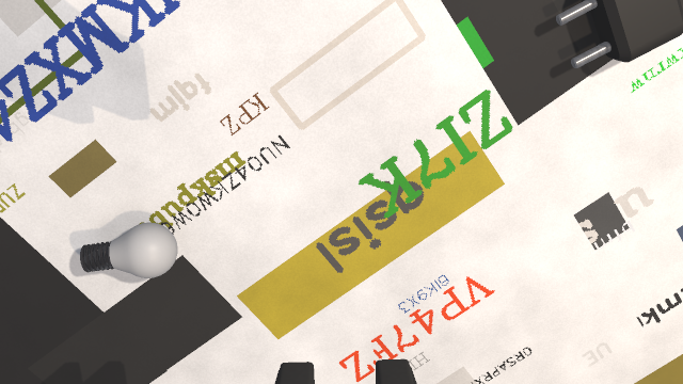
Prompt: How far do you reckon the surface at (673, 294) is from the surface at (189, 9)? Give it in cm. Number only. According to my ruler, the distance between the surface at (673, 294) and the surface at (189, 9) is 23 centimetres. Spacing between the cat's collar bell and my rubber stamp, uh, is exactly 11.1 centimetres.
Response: 23

